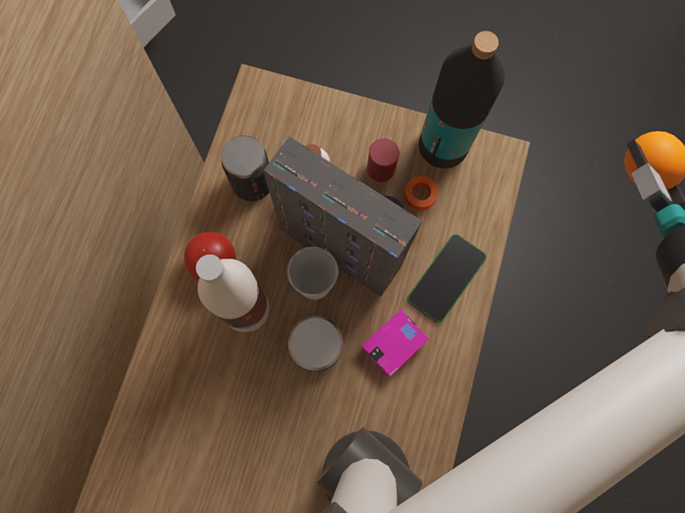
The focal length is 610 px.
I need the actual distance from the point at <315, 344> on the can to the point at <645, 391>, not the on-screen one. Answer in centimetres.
54.2 cm
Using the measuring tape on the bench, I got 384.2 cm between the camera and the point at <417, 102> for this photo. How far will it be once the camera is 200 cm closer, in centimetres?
184.2 cm
